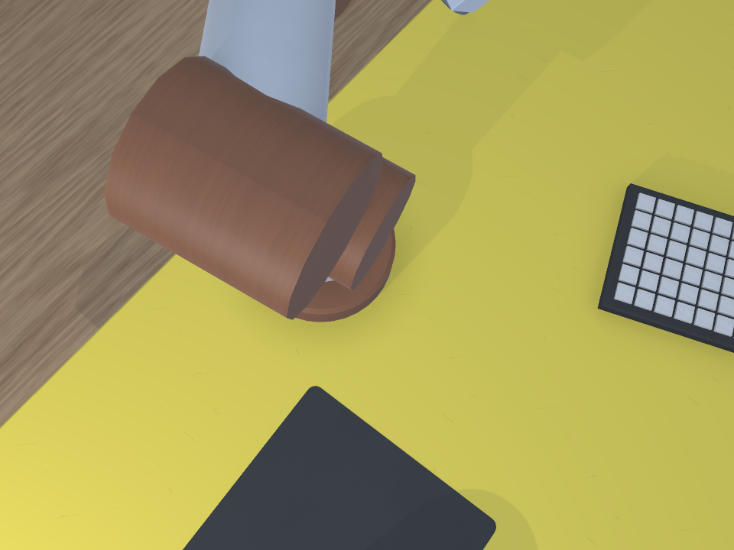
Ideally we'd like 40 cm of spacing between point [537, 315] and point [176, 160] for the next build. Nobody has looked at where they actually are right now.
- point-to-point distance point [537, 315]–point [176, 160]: 45 cm
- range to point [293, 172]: 39.9 cm
